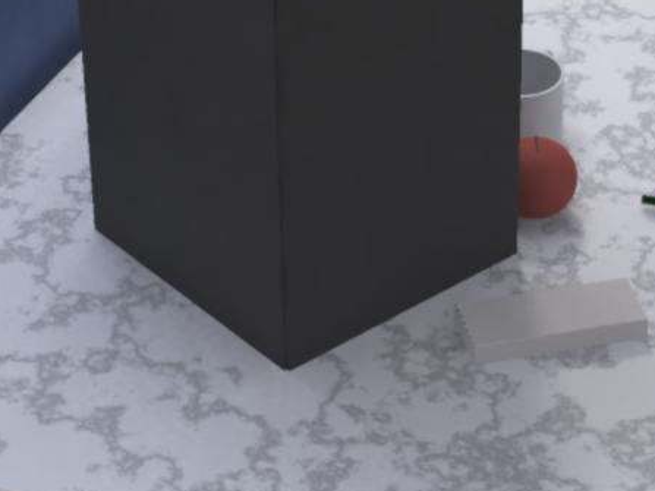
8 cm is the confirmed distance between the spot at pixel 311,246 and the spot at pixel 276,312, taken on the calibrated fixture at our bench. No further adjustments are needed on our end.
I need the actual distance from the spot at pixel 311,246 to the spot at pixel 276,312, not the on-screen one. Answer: 8 cm
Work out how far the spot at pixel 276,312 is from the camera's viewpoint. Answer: 296 cm.
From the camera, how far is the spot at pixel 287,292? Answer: 294 cm.
